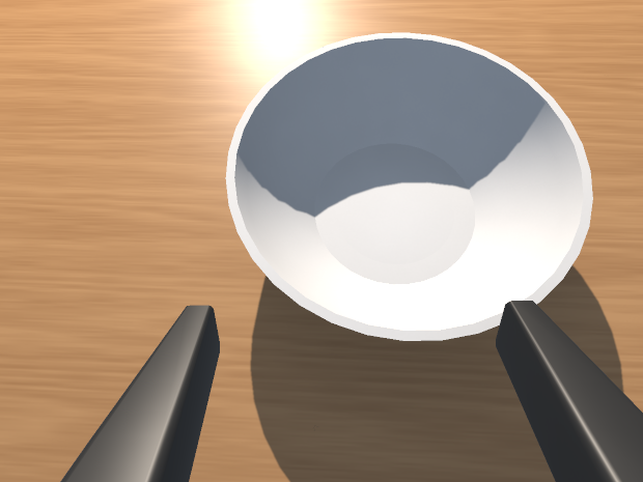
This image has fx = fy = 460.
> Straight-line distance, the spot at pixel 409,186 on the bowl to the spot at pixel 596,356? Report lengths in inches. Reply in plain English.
Measured point to point, the spot at pixel 409,186 on the bowl and the spot at pixel 596,356 are 3.7 inches apart.
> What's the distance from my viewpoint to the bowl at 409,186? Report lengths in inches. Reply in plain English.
The camera is separated from the bowl at 409,186 by 7.5 inches.
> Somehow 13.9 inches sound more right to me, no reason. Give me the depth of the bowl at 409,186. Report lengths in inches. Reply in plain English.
Along the camera's viewing axis, the bowl at 409,186 is 7.5 inches out.
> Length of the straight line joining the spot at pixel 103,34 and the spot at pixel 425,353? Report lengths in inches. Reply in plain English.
In the real scene, the spot at pixel 103,34 and the spot at pixel 425,353 are separated by 8.8 inches, point to point.
